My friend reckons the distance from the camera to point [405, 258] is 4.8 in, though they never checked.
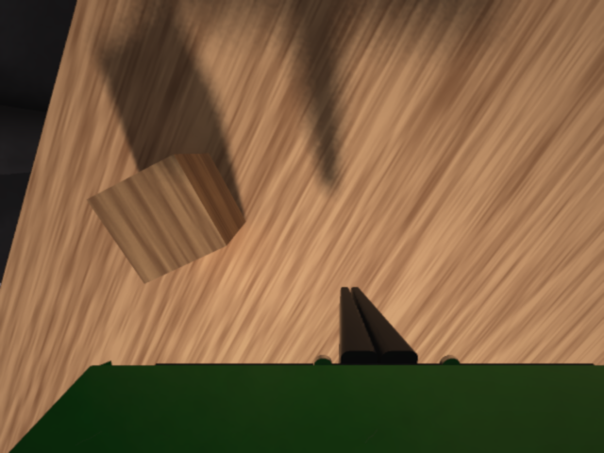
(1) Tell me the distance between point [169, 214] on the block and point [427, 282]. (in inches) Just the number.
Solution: 5.4
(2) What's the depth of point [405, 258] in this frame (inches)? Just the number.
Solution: 6
